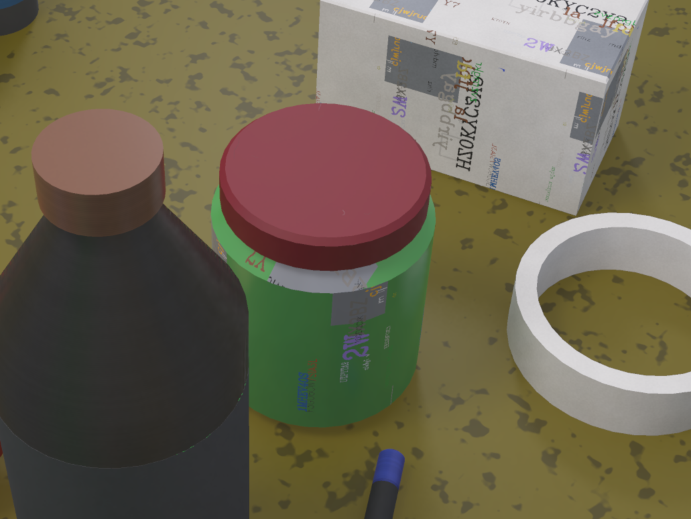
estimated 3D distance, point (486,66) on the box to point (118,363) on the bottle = 26.6 centimetres
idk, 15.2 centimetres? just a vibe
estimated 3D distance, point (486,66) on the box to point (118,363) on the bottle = 26.6 centimetres
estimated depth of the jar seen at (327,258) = 43.3 centimetres
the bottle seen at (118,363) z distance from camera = 32.8 centimetres
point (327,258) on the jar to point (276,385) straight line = 6.5 centimetres
